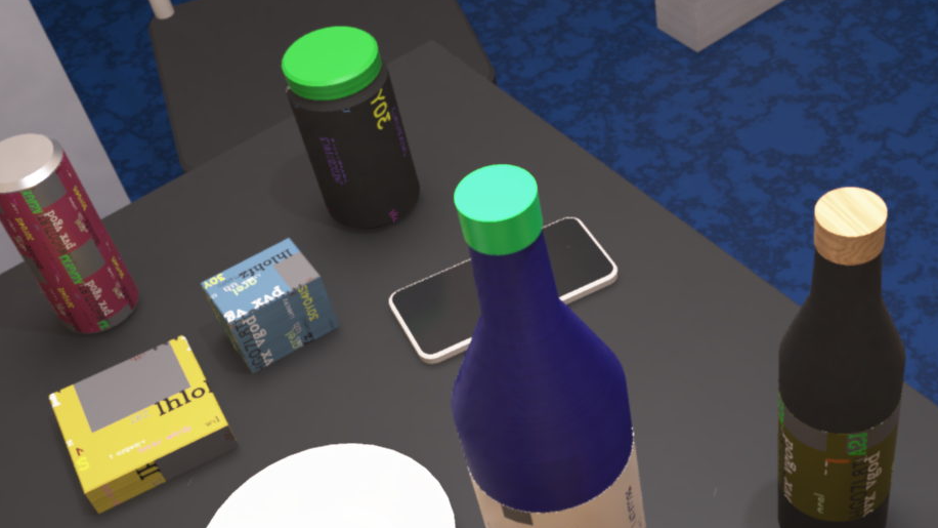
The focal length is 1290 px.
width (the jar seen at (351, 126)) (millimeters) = 65
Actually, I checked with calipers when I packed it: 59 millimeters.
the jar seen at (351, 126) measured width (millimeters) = 59
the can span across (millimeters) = 48
